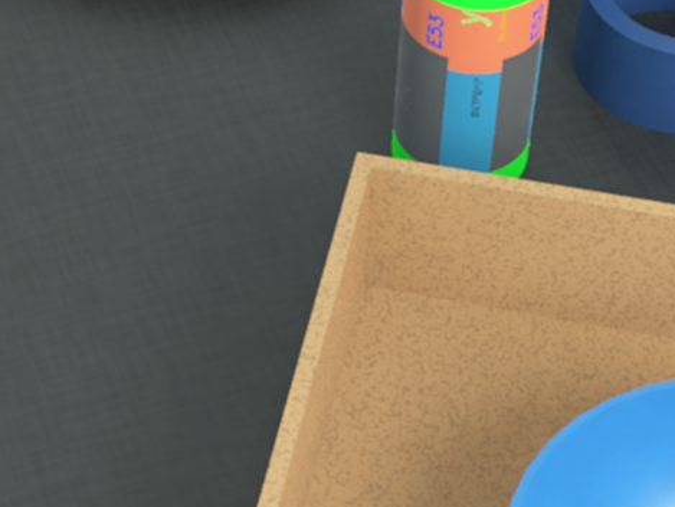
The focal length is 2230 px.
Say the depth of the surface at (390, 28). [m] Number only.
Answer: 1.078
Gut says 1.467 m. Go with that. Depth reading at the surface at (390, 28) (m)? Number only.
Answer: 1.078
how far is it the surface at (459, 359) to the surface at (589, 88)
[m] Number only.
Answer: 0.18
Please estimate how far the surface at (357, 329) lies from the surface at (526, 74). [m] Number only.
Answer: 0.132
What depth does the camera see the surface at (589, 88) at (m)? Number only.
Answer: 1.049
